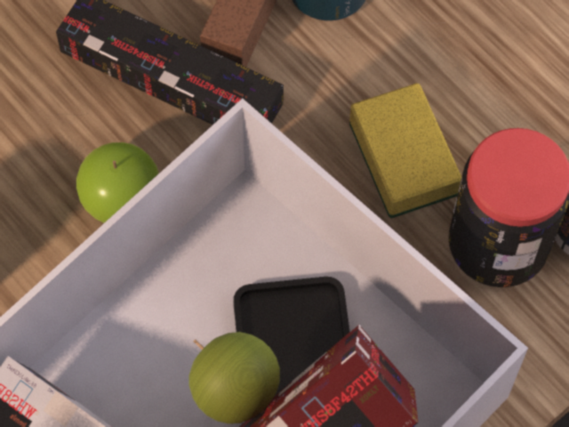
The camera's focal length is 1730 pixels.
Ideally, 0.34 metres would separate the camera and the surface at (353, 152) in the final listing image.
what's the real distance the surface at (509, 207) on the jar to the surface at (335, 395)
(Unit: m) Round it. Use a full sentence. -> The segment joining the surface at (509, 207) on the jar and the surface at (335, 395) has a length of 0.24 metres.
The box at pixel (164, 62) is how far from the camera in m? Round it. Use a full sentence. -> The box at pixel (164, 62) has a depth from the camera of 1.48 metres.
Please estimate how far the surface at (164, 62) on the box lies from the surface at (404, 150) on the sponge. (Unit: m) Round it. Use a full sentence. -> A straight line from the surface at (164, 62) on the box to the surface at (404, 150) on the sponge would be 0.22 metres long.
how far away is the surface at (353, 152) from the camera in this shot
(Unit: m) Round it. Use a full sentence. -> Along the camera's viewing axis, the surface at (353, 152) is 1.49 metres out.
